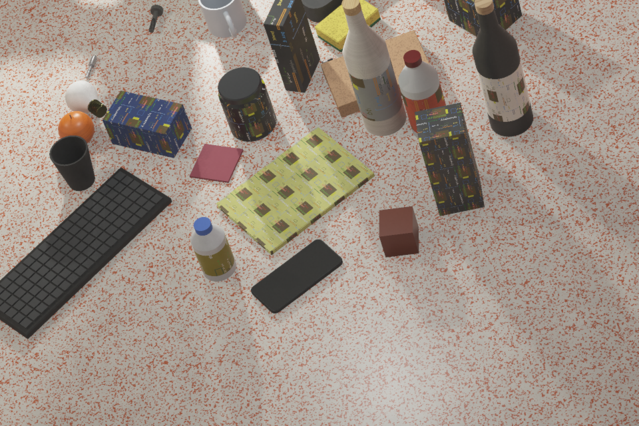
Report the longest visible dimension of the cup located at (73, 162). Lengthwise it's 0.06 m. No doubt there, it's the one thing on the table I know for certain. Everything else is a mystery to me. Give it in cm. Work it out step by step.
Physical size = 6.0 cm (your figure)
No estimate is needed, so the answer is 6.0 cm.
